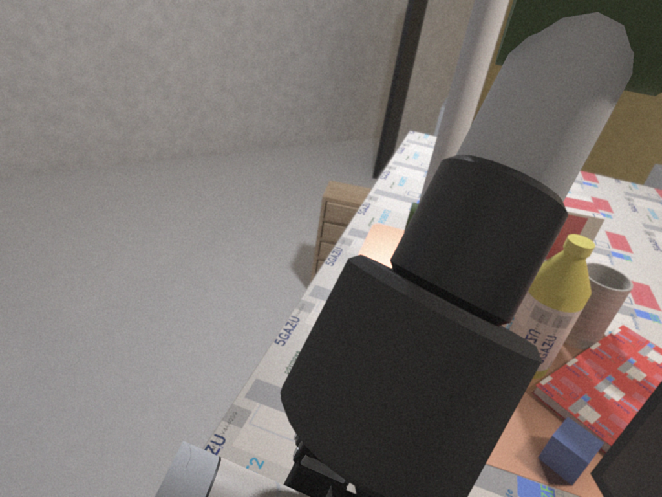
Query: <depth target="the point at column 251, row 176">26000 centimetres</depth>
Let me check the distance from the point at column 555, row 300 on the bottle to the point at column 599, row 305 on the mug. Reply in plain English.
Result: Straight line: 13.6 centimetres.
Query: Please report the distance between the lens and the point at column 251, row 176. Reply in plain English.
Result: I think there's been a mix-up: it looks like 298.2 centimetres, not 26000 centimetres.
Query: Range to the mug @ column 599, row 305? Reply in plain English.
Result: I'd estimate 61.5 centimetres.
